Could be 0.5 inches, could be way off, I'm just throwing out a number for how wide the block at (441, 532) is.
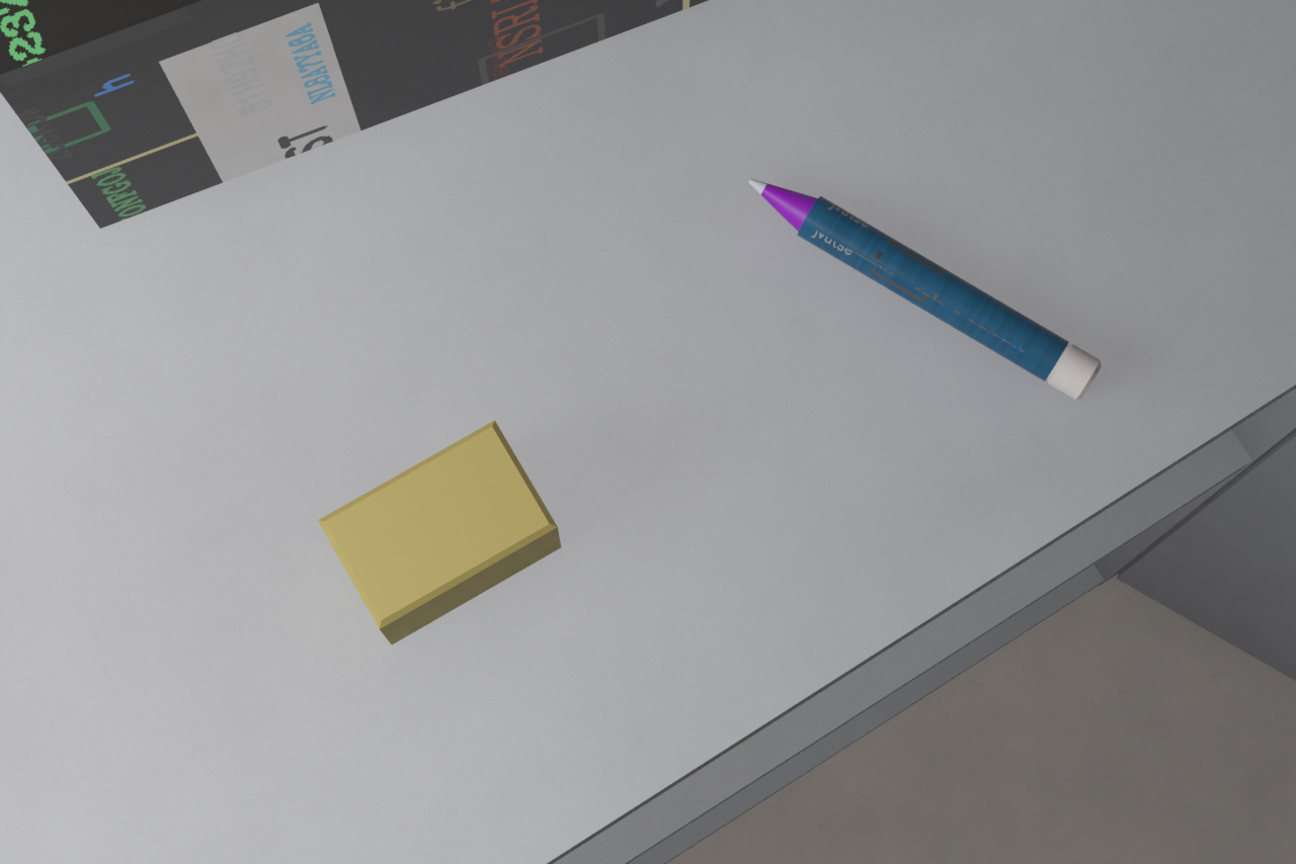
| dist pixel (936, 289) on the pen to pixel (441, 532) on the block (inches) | 5.1 |
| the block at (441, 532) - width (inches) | 1.7 |
